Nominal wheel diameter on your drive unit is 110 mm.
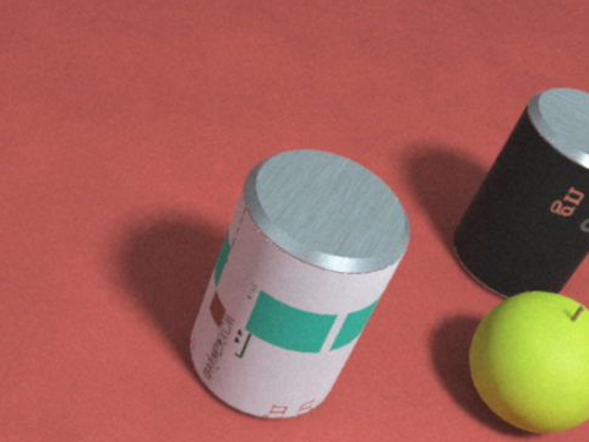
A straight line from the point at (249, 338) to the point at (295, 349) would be 21 mm long.
